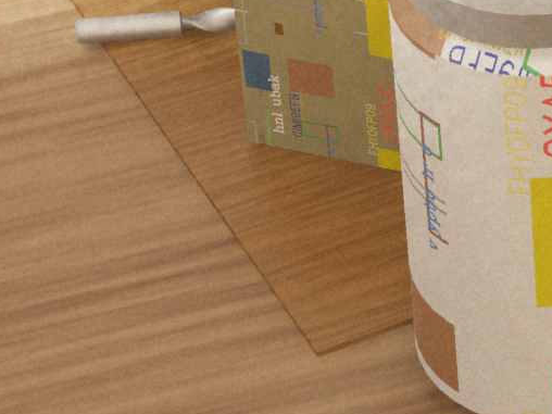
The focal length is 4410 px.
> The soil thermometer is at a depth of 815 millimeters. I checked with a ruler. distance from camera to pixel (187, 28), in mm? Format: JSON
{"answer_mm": 1403}
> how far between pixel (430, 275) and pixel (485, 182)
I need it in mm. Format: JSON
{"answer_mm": 51}
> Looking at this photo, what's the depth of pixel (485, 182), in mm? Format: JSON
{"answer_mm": 1188}
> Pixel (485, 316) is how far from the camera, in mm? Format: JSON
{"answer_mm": 1222}
